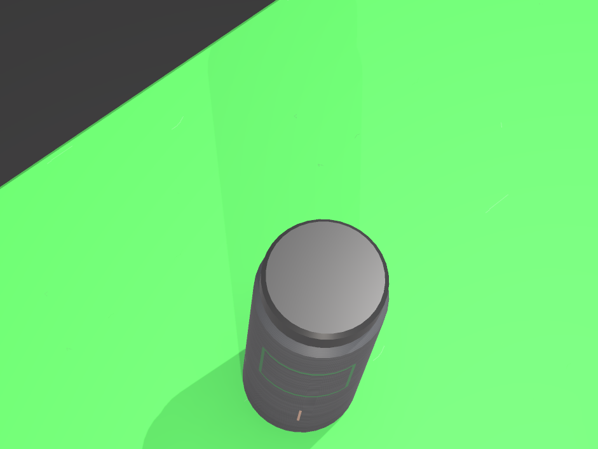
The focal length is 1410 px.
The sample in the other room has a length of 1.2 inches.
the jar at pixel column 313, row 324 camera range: 23.4 inches
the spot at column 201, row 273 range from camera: 29.9 inches
